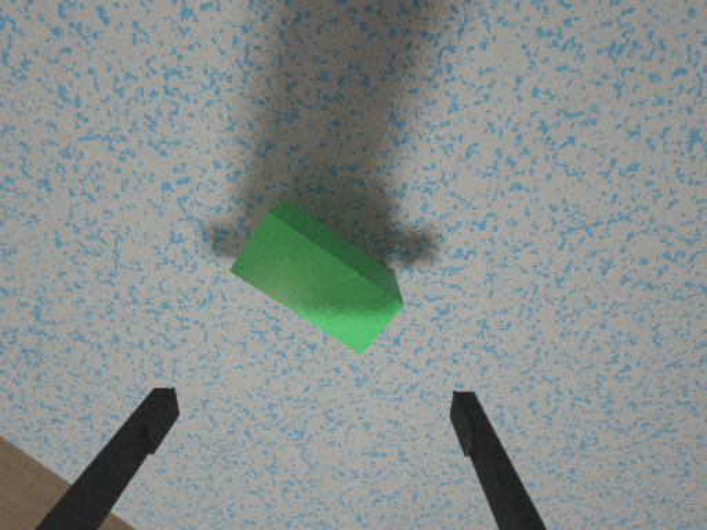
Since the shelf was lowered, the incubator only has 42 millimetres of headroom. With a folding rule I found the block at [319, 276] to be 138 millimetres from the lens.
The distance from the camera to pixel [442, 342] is 189 millimetres.
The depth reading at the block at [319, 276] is 138 millimetres.
